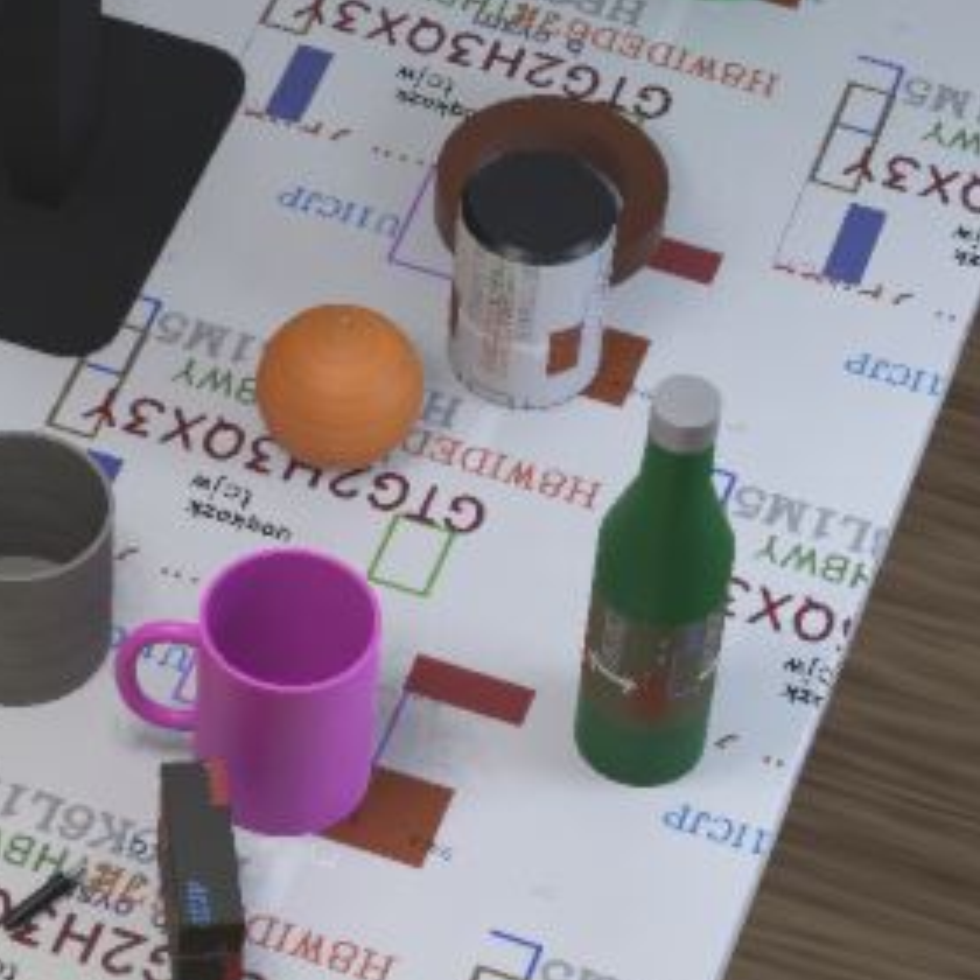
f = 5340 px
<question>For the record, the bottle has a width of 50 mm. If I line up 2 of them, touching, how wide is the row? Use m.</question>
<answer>0.1</answer>
